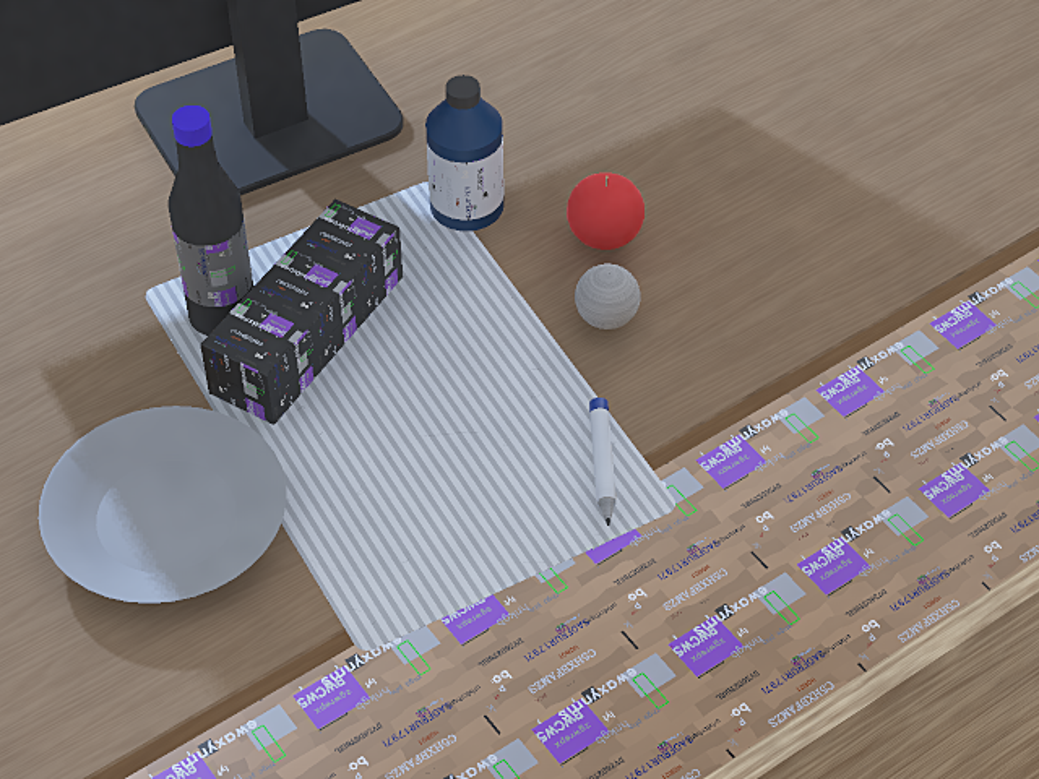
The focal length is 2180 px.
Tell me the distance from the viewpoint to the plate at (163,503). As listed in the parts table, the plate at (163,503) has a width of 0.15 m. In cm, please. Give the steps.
Physical size ≈ 15.0 cm, as given
Edge pixels: (40, 516), (284, 492)
Apparent size = √((284 - 40)² + (516 - 492)²) = 245 px
Depth = focal length · physical size / apparent size = 2180 · 15.0 / 245 = 133.5 cm
